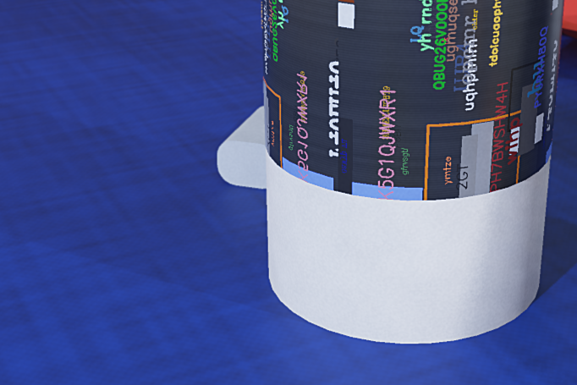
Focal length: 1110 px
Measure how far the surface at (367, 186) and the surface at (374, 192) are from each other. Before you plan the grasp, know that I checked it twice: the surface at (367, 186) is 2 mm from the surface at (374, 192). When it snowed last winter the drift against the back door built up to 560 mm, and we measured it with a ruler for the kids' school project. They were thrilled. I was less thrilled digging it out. 2 mm
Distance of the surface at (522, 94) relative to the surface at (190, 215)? Roughly 118 mm
